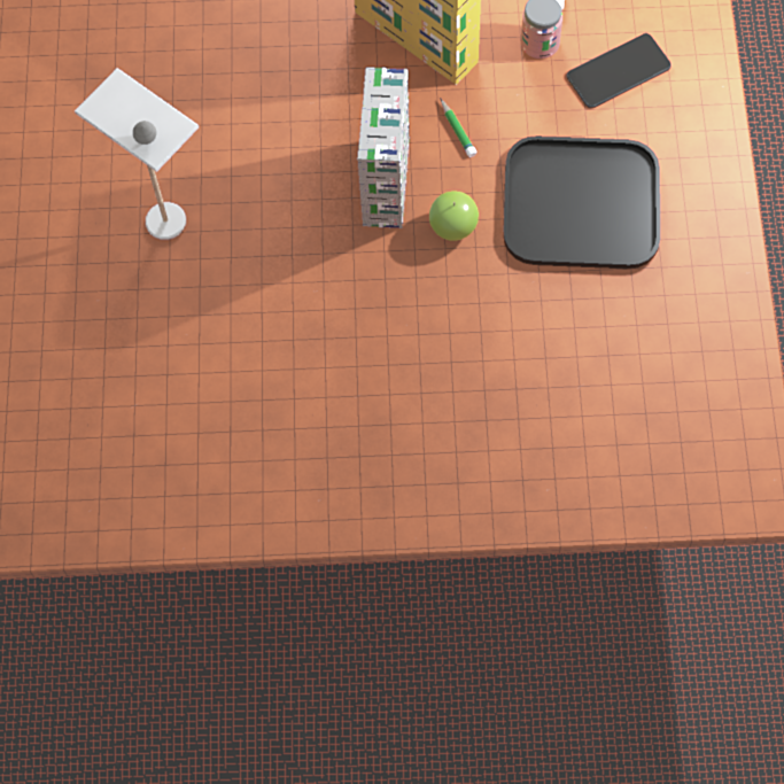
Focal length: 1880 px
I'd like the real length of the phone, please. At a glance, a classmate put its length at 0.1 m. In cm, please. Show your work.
Depth ≈ 293.5 cm
Edges: (576, 91), (660, 49)
Size in pixels = √((660 - 576)² + (91 - 49)²) = 94 px
Actual size = depth × size in pixels / focal length = 293.5 × 94 / 1880 = 14.7 cm
